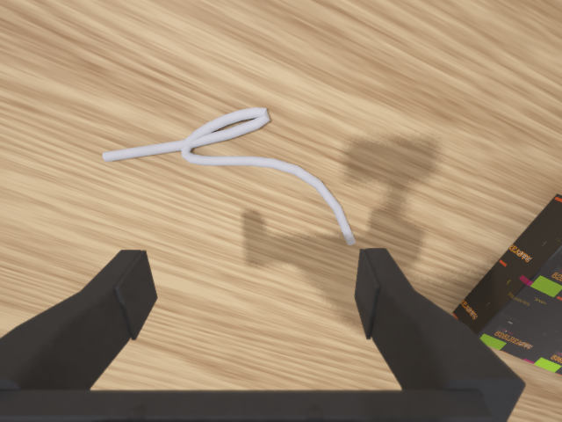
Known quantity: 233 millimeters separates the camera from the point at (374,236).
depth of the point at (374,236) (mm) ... 233
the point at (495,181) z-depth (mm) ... 217
